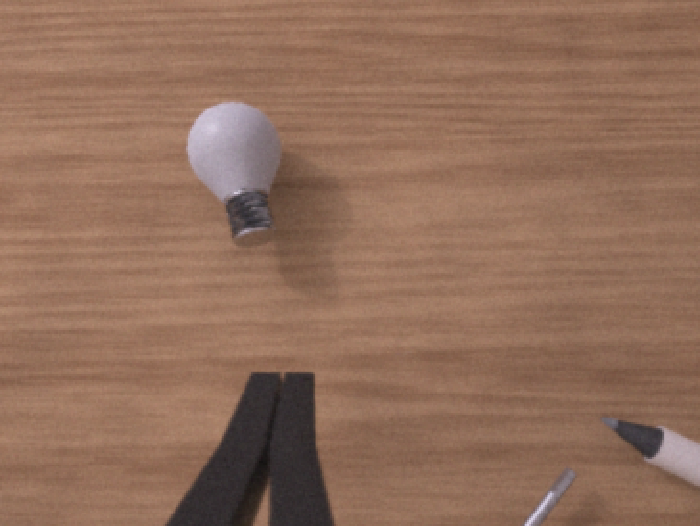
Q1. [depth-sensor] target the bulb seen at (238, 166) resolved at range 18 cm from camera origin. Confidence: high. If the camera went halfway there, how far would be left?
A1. 9 cm

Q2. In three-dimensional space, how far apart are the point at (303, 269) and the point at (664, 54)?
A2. approx. 16.1 cm

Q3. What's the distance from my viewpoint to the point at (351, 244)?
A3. approx. 19.9 cm

